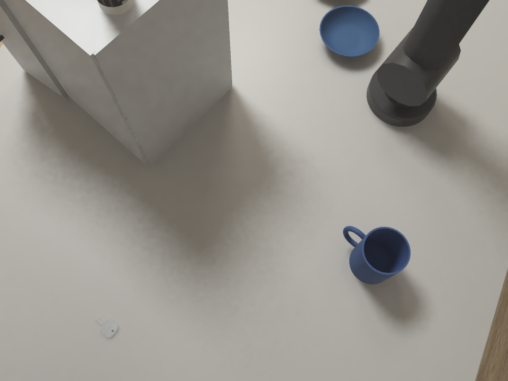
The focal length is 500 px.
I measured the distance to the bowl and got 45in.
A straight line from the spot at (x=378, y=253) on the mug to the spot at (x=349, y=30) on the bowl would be 20in long.
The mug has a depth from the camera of 38in.
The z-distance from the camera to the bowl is 45in.
